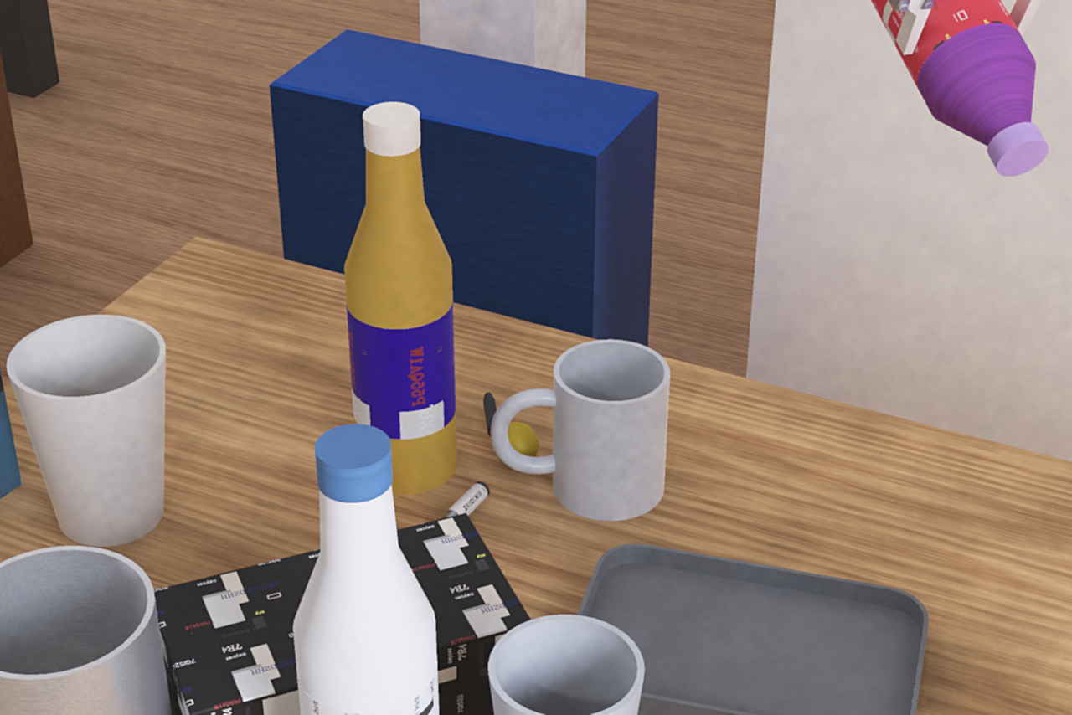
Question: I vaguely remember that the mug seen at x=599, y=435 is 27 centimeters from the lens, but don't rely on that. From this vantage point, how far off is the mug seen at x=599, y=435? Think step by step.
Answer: Physical span: about 9.9 cm
Endpoints: (492, 424), (666, 433)
Span in the image = sqrt((666 - 492)^2 + (433 - 424)^2) = 174 px
Focal length: about 1840 px
Distance = focal length * physical span / span in the image = 1840 * 9.9 / 174 = 104.7 cm
